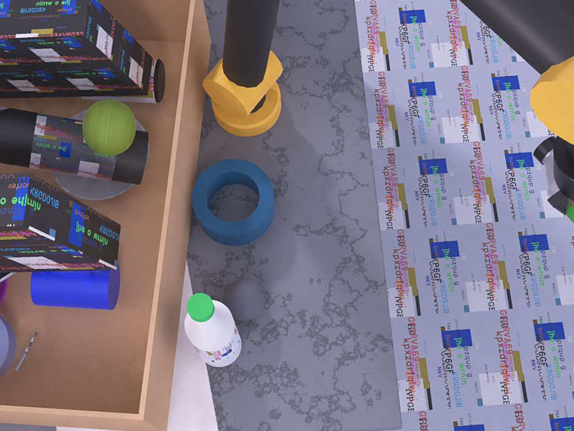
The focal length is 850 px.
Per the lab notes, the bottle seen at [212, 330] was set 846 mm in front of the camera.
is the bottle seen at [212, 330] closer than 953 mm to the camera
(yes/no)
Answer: yes
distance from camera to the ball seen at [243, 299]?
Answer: 959 mm
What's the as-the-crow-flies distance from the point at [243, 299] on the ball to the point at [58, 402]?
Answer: 242 mm
